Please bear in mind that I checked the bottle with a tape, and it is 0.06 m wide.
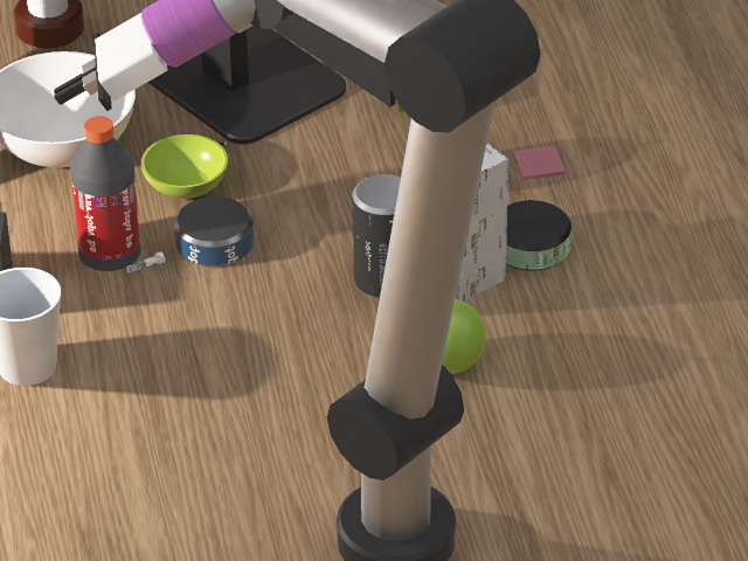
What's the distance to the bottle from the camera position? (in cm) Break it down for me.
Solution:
Real size ≈ 6.0 cm, as given
Edges: (72, 196), (136, 190)
Size in the image = √((136 - 72)² + (196 - 190)²) = 64 px
Focal length ≈ 2890 px
Depth = focal length · real size / size in the image = 2890 · 6.0 / 64 = 270.9 cm
